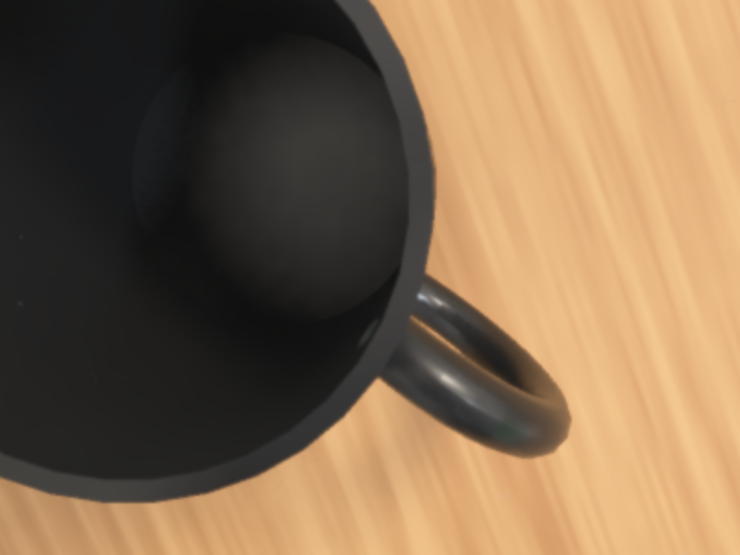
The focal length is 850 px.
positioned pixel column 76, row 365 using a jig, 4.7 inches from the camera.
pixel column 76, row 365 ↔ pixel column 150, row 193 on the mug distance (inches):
2.5
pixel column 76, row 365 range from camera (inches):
4.7
